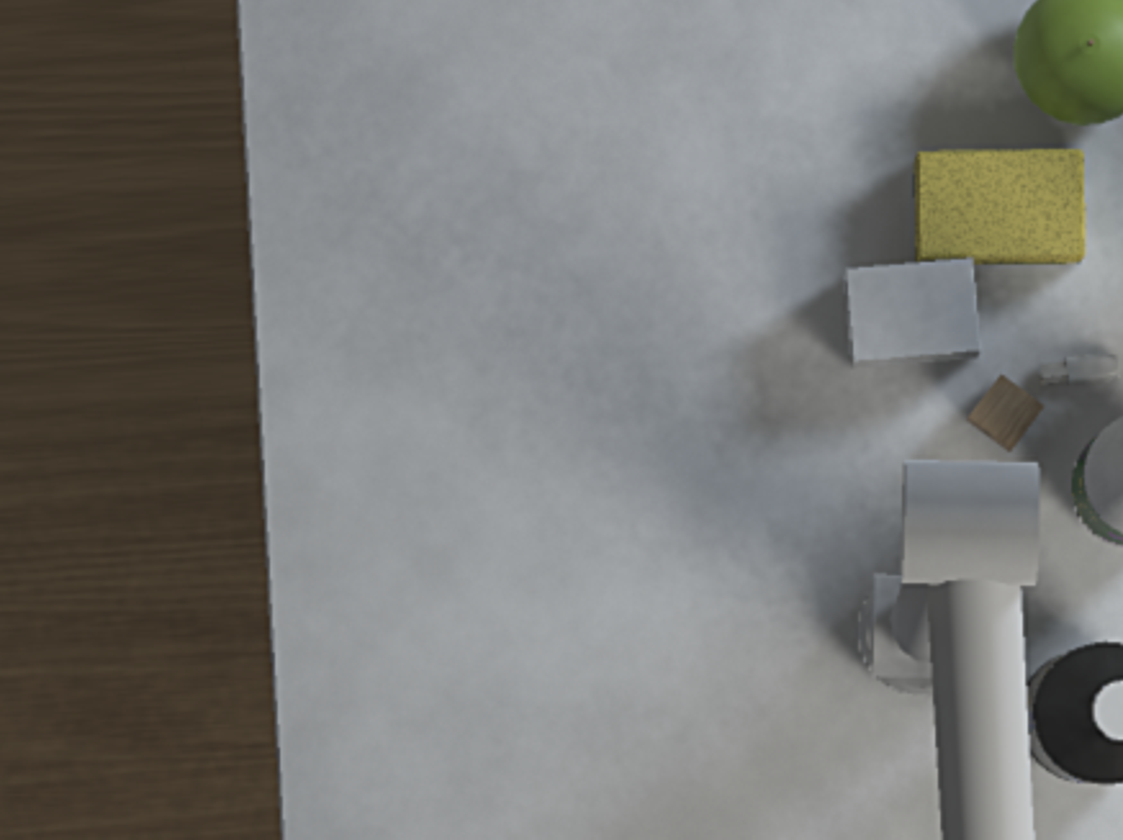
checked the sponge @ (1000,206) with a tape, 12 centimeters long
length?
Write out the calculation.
Real size ≈ 12.0 cm (your figure)
So the length is 12.0 cm.
